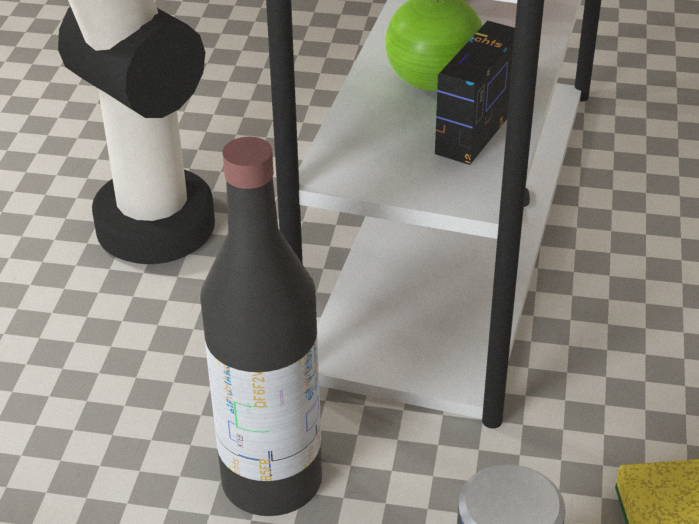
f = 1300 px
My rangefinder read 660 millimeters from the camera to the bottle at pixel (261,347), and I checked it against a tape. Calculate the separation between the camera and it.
From what you told me, 660 millimeters.

